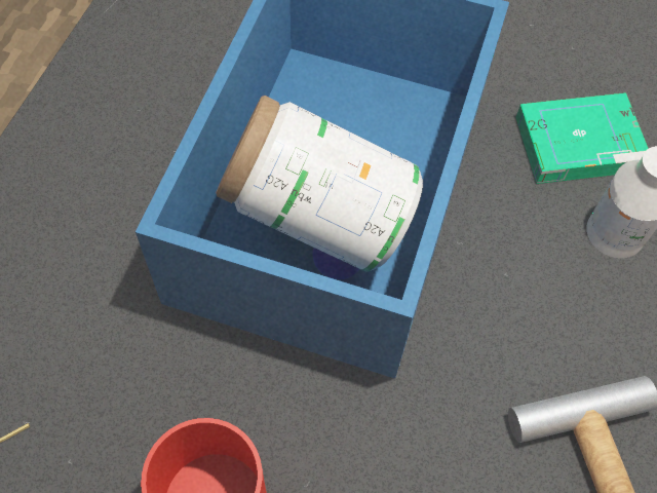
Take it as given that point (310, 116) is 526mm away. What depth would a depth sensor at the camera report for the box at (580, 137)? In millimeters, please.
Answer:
669mm
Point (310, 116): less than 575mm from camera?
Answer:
yes
